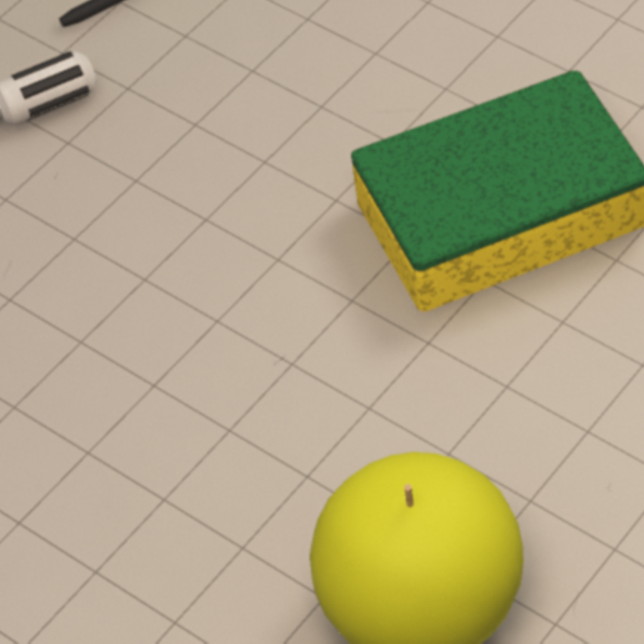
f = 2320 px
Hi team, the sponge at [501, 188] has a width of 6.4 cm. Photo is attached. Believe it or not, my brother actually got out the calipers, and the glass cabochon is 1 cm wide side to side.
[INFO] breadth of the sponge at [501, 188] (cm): 6.4
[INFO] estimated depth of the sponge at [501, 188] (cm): 81
